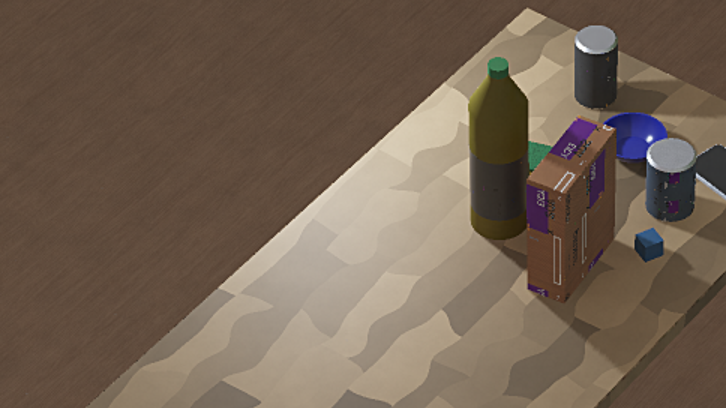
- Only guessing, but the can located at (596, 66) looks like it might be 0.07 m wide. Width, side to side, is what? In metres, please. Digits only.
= 0.06
